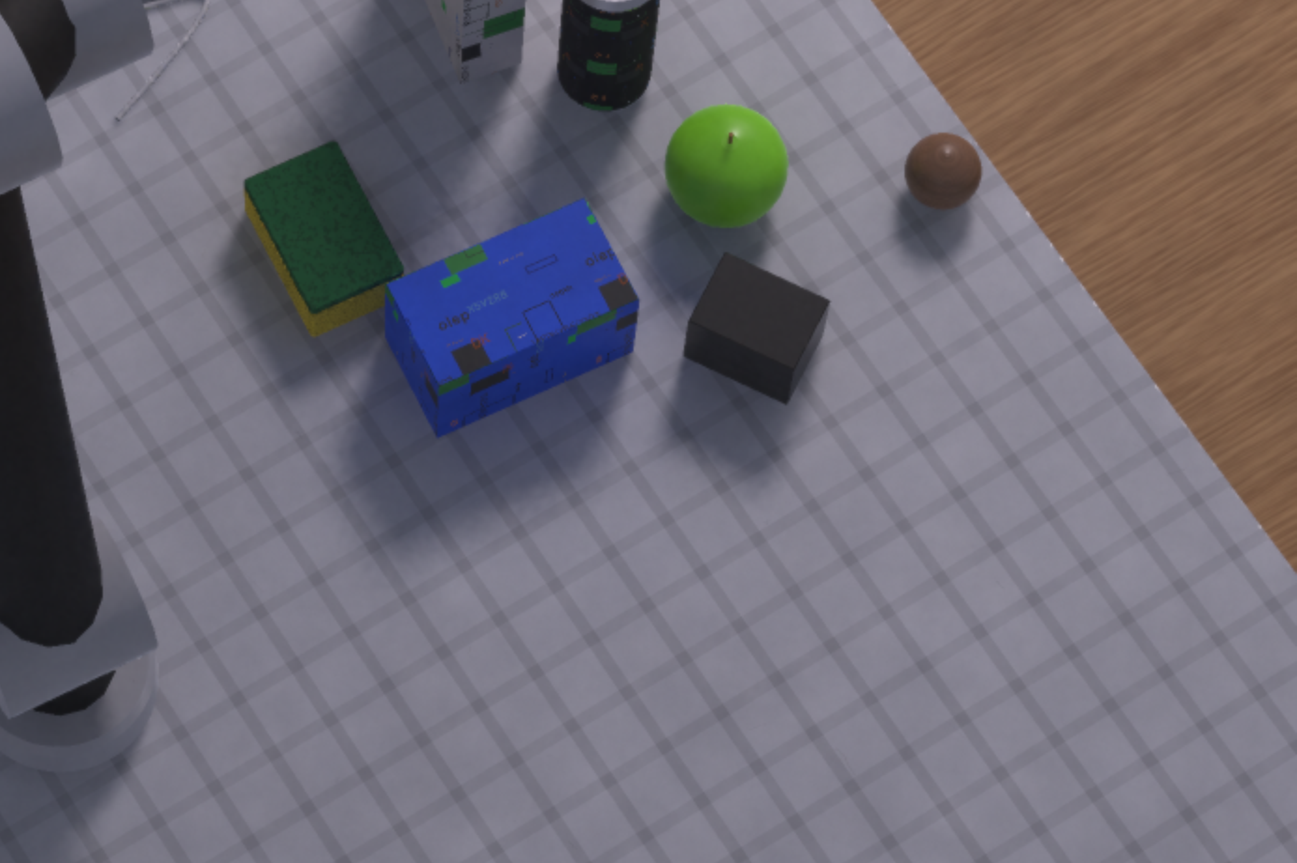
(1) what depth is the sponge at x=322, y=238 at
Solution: Around 2.74m
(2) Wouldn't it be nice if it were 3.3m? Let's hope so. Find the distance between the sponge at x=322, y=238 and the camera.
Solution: Around 2.74m
